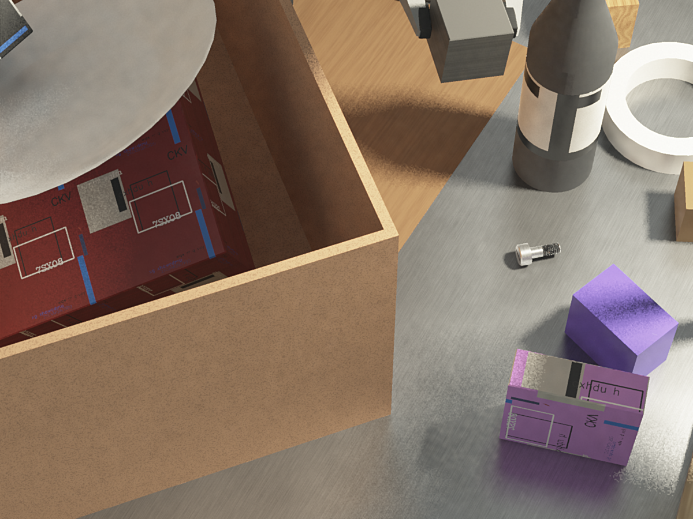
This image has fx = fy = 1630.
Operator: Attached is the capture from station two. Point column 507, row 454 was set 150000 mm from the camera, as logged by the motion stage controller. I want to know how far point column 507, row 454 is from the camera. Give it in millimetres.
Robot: About 1083 mm, going by the photo. Is 150000 mm a typo?
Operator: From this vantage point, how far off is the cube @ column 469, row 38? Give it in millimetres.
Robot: 847 mm
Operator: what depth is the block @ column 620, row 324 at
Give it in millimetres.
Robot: 1079 mm
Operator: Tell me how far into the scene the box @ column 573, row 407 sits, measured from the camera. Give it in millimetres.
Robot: 1029 mm
